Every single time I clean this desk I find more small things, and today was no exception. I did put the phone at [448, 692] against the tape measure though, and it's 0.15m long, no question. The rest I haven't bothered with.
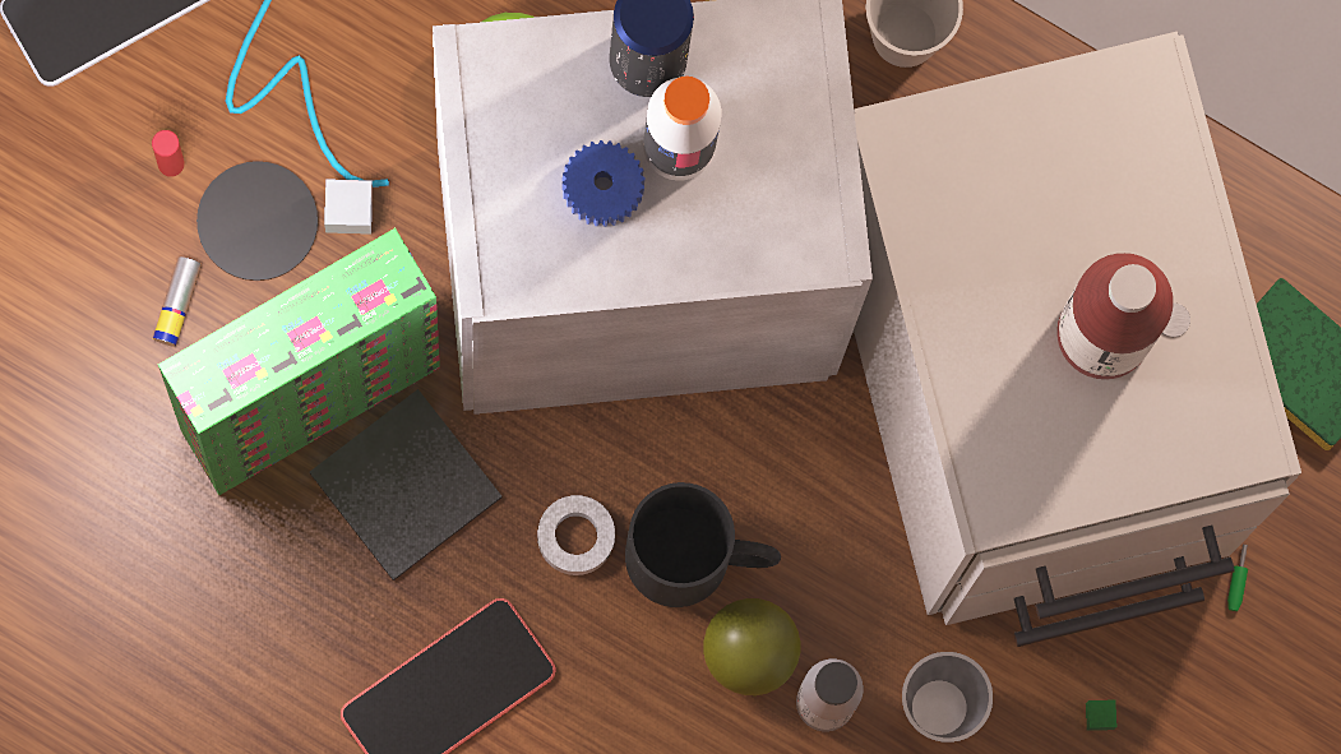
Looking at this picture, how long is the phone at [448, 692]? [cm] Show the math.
Real size = 15.0 cm (your figure)
No estimate is needed, so the answer is 15.0 cm.
